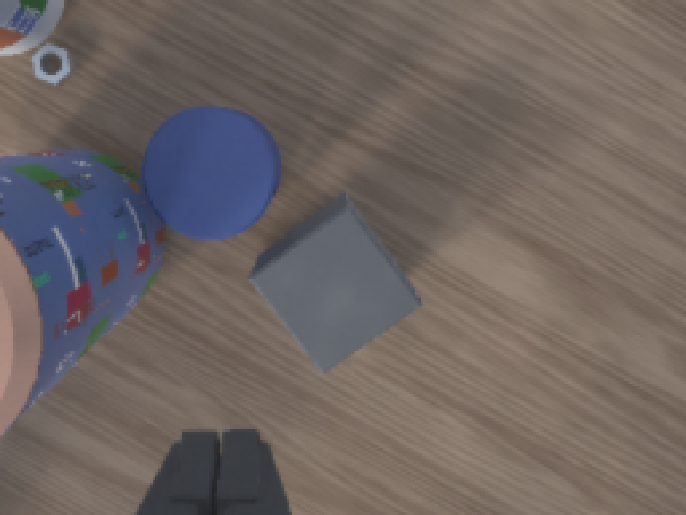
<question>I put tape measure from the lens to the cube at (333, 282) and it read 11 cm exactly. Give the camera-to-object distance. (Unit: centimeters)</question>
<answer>11 cm</answer>
